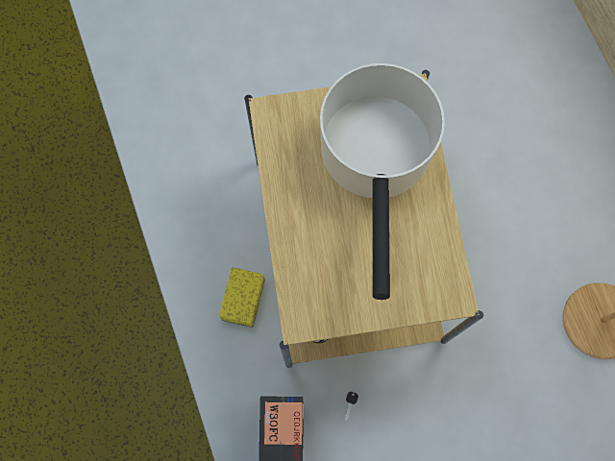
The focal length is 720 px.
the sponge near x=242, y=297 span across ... 2.4 inches
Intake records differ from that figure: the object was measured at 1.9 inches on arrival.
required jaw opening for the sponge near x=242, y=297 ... 1.9 inches
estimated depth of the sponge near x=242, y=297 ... 39.6 inches
